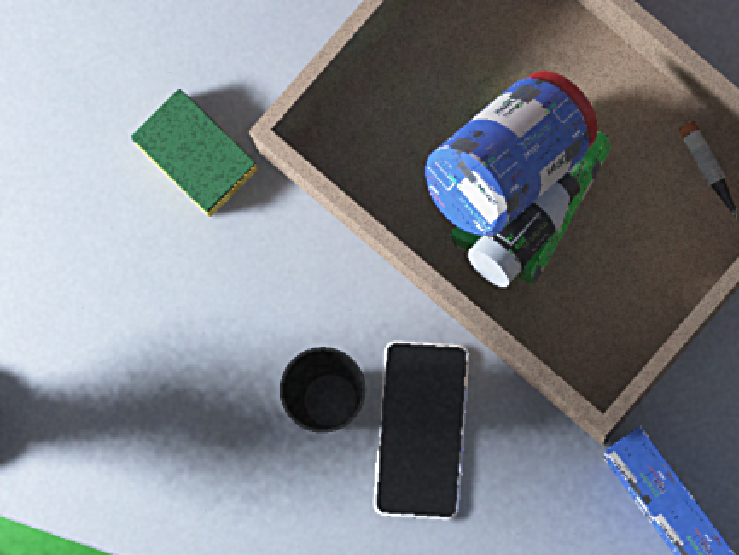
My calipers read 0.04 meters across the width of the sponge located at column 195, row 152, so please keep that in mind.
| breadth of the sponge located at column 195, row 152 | 0.04 meters |
